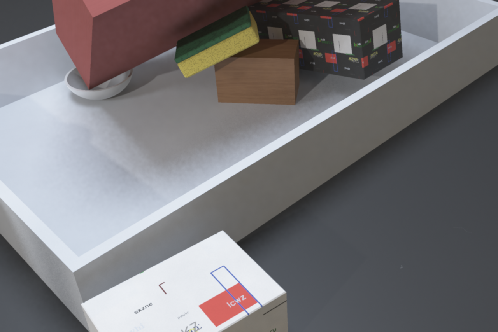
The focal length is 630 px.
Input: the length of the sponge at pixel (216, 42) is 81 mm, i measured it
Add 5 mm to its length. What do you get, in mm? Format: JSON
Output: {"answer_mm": 86}
